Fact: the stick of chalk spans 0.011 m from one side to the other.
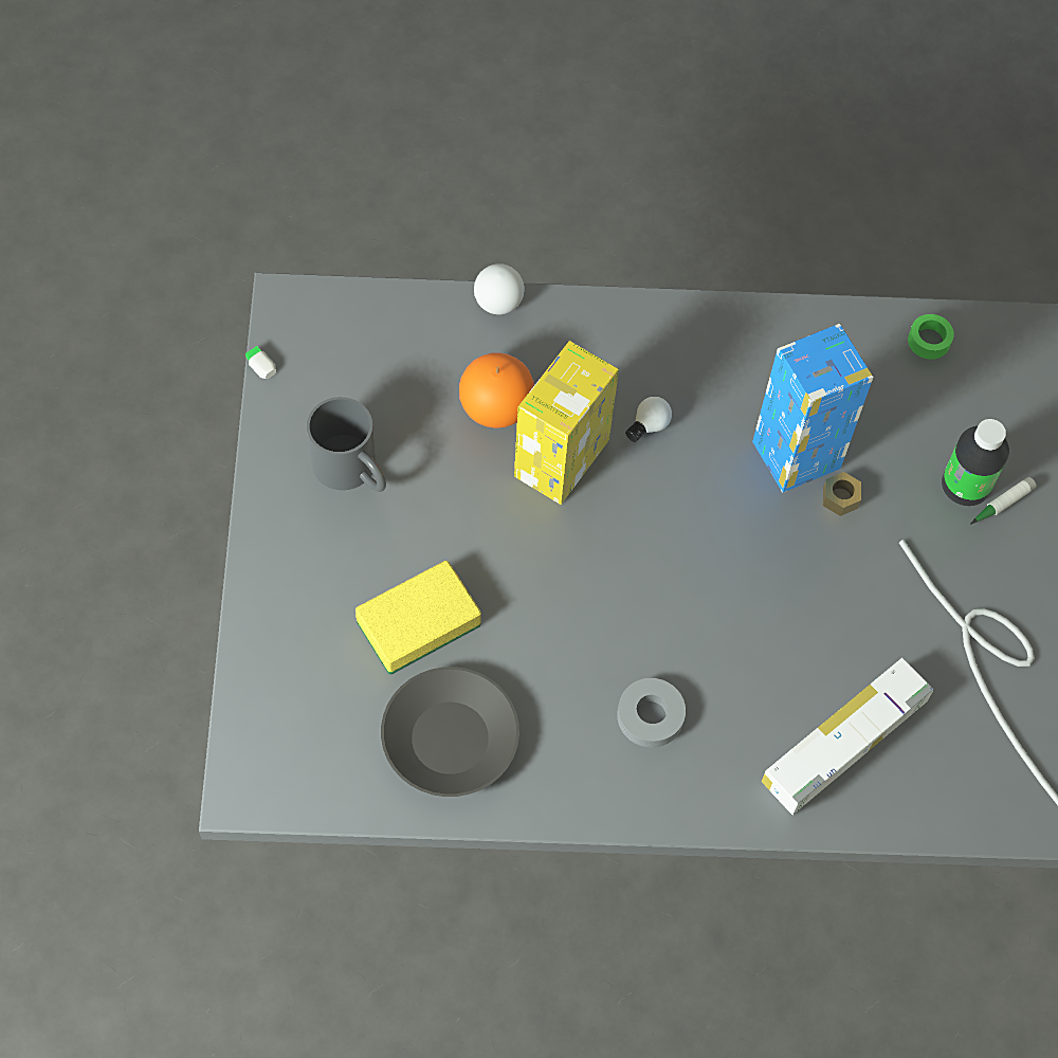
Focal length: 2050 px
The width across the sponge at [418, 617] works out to 0.08 m.
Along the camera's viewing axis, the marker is 2.23 m out.
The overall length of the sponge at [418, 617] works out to 0.12 m.
